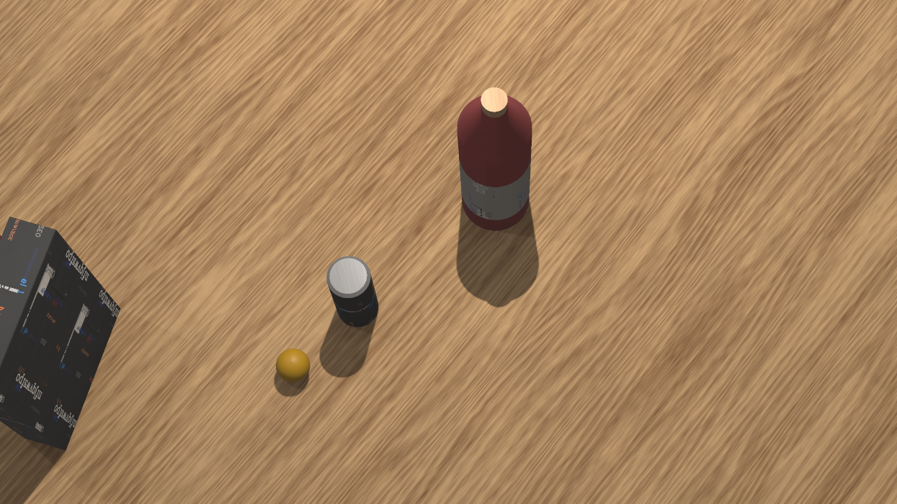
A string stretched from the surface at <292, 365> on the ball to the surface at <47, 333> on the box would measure 0.3 metres.
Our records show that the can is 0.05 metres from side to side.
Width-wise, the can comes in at 0.05 metres.
